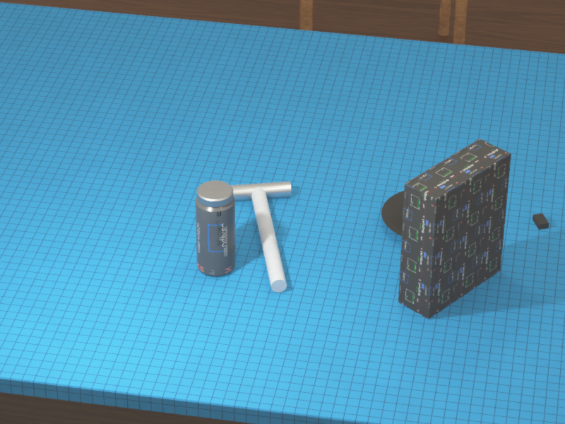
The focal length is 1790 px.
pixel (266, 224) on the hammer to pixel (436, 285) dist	1.1 ft.
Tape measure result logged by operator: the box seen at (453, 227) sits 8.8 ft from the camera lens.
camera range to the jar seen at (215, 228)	9.1 ft.
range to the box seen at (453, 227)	8.8 ft.
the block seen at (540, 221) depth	9.6 ft.
